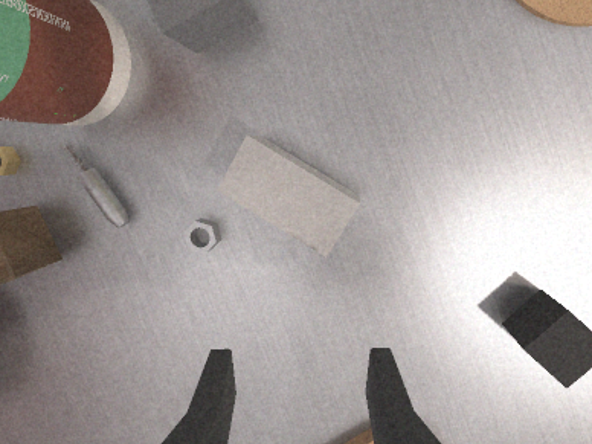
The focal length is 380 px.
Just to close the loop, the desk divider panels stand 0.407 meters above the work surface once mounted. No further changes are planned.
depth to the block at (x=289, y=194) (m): 0.173
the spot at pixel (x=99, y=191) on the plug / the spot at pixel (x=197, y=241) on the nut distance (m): 0.058
